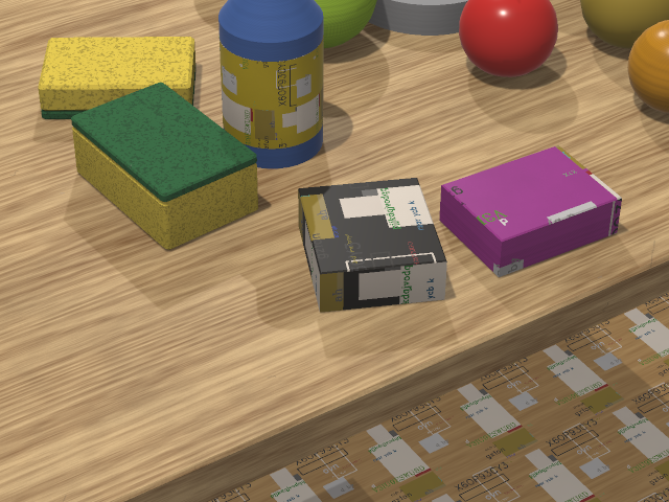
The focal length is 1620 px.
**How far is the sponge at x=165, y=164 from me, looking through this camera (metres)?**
0.933 meters

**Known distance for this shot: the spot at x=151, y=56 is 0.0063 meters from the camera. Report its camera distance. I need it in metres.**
About 1.056 meters, going by the photo. Is 0.0063 meters a typo?

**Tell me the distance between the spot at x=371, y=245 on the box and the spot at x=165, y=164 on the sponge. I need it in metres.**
0.132 meters

